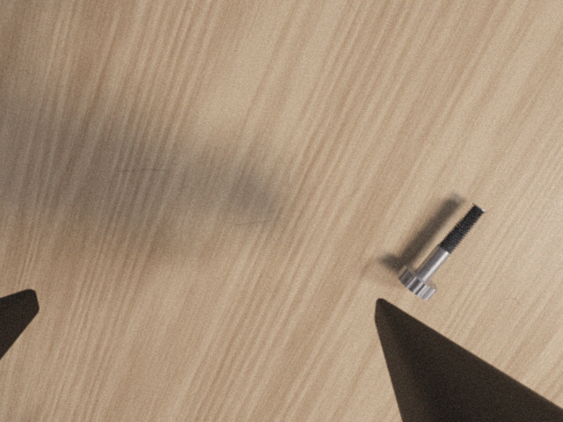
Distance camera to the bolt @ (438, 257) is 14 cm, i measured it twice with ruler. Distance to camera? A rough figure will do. 14 cm
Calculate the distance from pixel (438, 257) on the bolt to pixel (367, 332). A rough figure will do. 4 cm
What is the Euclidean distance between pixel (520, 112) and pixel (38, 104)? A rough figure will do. 19 cm
